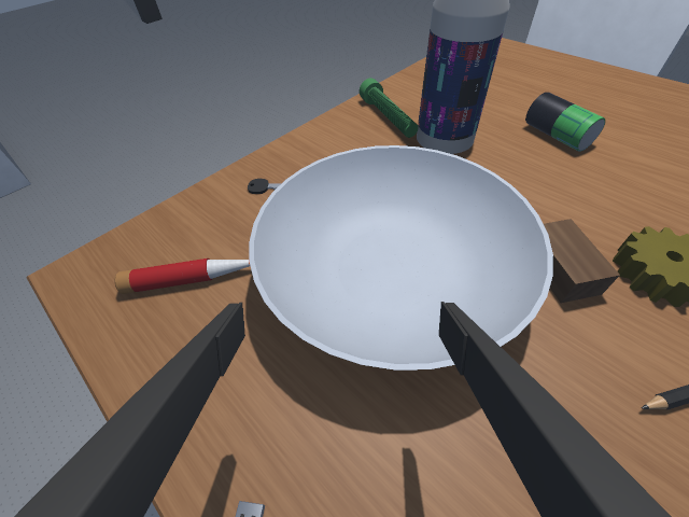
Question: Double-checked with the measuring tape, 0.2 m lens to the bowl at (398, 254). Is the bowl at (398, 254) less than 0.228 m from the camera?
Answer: Yes.

